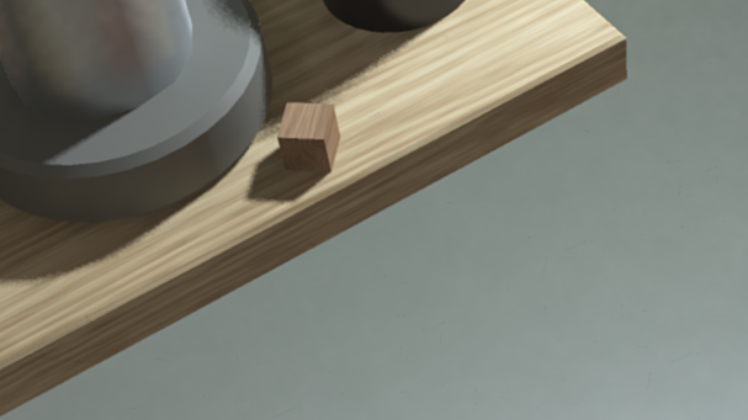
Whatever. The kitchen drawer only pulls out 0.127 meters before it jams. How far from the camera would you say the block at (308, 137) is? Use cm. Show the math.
Actual size ≈ 2.8 cm
Opposite edges: (277, 136), (339, 138)
Size in the image = √((339 − 277)² + (138 − 136)²) = 62 px
Focal length ≈ 1560 px
Depth = focal length × actual size ÷ size in the image = 1560 × 2.8 ÷ 62 = 70.5 cm
